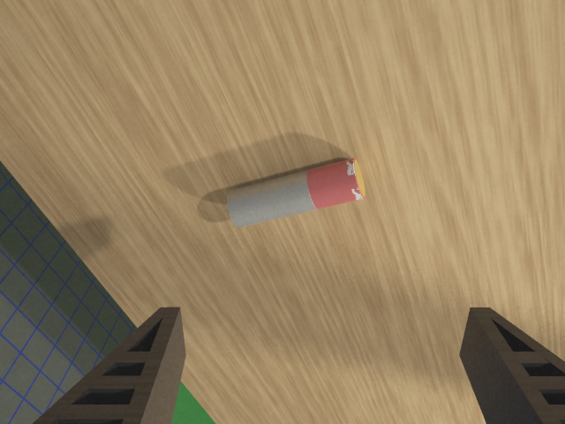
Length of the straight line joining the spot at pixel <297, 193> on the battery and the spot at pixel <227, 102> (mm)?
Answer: About 57 mm
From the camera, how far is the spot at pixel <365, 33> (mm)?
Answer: About 206 mm
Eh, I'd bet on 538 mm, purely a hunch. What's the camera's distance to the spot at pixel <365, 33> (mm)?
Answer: About 206 mm
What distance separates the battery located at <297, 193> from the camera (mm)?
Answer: About 240 mm
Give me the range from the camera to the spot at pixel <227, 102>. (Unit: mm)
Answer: About 235 mm
